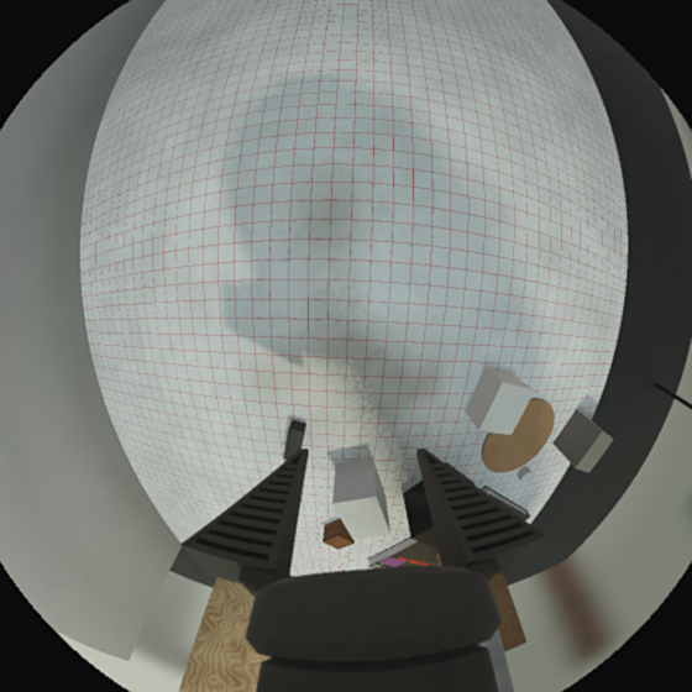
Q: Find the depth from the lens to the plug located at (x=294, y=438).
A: 19.8 cm
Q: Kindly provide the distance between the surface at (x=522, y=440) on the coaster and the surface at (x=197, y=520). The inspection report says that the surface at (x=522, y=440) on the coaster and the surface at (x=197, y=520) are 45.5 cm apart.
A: 45.5 cm
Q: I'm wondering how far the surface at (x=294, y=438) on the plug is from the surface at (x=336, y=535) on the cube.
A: 14.3 cm
